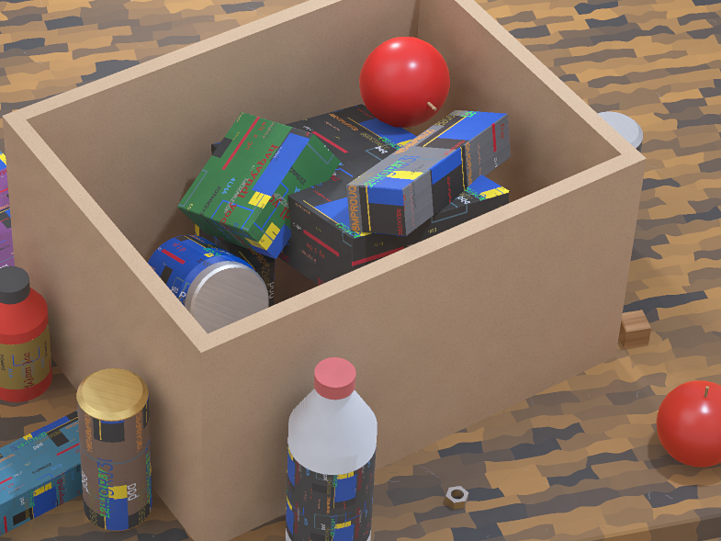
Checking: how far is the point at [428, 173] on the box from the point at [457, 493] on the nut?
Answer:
~0.26 m
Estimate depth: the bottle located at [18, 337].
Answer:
~1.97 m
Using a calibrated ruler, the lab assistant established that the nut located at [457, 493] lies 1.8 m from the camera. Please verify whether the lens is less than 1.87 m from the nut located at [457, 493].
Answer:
yes
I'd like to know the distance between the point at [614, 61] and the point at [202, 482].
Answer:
~0.66 m
